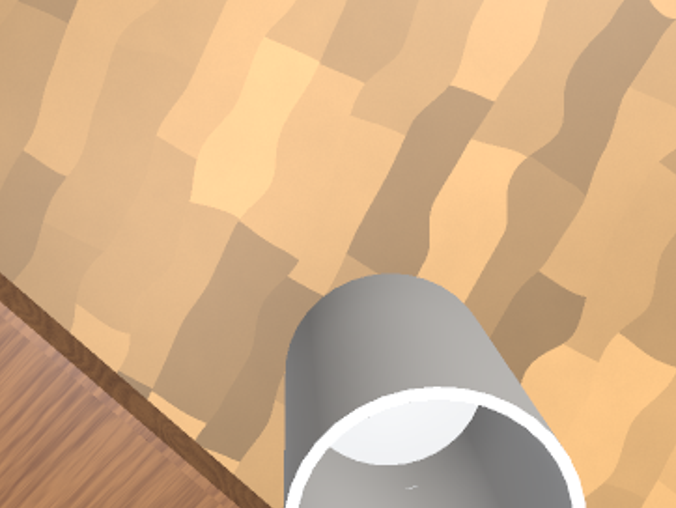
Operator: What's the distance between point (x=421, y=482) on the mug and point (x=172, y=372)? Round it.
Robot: About 4 in.
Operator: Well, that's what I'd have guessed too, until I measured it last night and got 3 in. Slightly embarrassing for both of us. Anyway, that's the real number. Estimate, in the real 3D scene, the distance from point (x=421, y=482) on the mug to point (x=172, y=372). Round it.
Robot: 3 in.
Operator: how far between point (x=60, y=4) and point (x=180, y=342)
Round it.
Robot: About 4 in.
